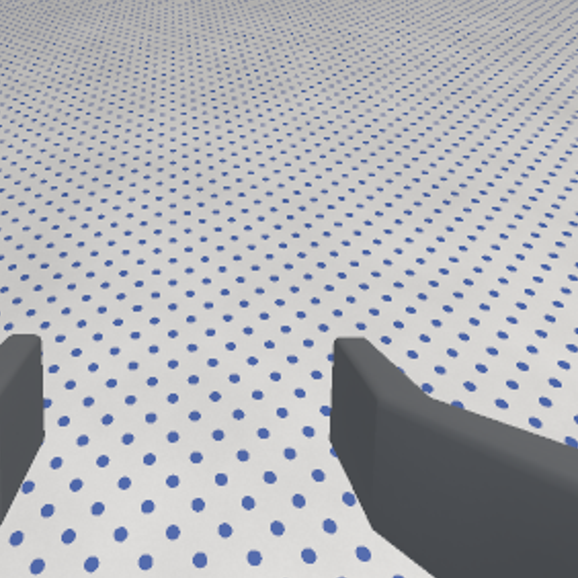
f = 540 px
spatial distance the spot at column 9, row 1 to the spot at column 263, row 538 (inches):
23.2
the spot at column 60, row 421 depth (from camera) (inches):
6.5
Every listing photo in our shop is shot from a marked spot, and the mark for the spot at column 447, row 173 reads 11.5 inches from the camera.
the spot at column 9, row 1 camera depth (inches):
20
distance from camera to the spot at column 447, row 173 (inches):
11.5
